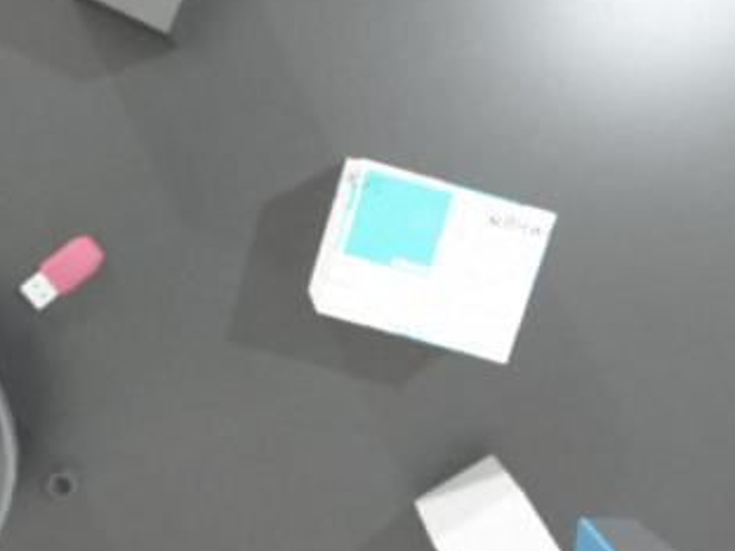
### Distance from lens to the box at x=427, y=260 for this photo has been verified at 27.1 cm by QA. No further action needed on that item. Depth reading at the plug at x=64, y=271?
29.1 cm.

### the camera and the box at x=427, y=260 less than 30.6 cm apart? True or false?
True.

